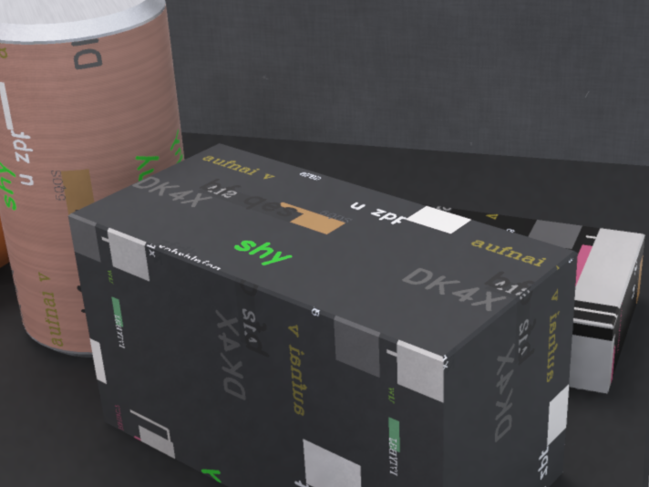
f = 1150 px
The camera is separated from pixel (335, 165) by 21.7 in.
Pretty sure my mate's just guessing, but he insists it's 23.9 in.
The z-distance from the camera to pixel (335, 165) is 21.7 in.
